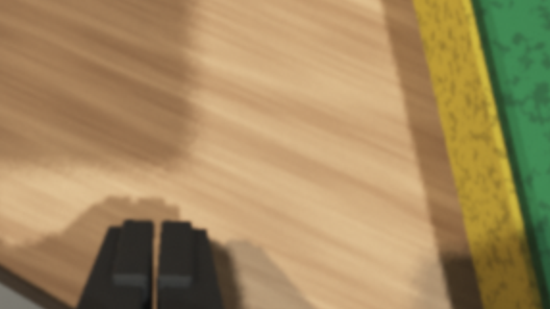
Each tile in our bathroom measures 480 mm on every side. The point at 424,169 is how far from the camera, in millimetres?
155 mm
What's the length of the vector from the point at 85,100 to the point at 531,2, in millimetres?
84 mm
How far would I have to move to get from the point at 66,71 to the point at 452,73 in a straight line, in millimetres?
75 mm
